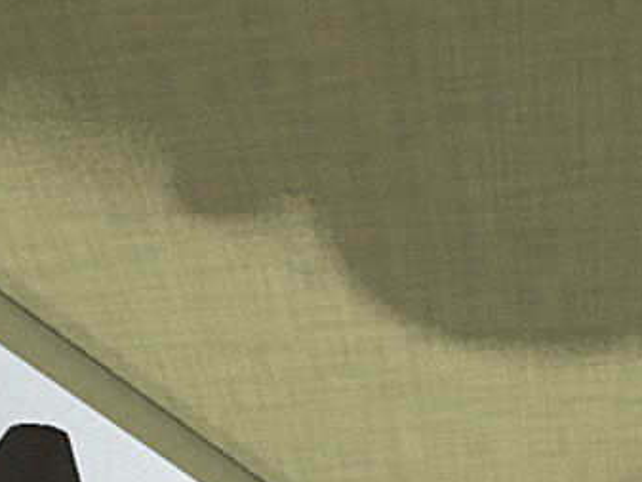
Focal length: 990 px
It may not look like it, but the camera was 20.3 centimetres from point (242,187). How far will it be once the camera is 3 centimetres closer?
17.3 centimetres
